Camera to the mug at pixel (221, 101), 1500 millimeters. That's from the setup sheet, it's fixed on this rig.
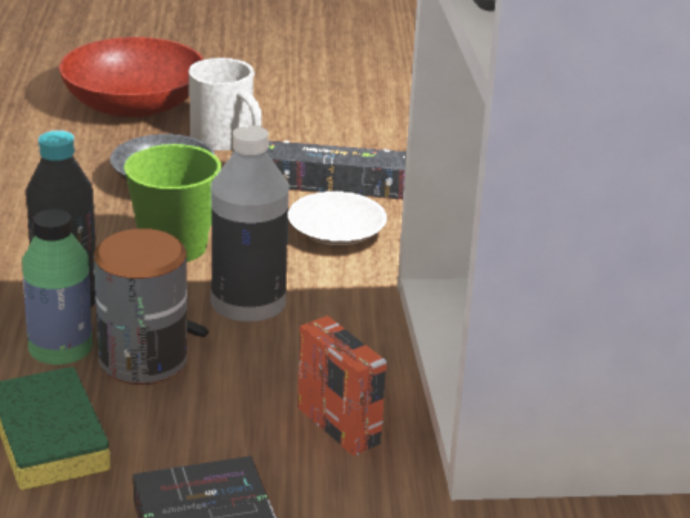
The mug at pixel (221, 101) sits 1500 millimeters from the camera.
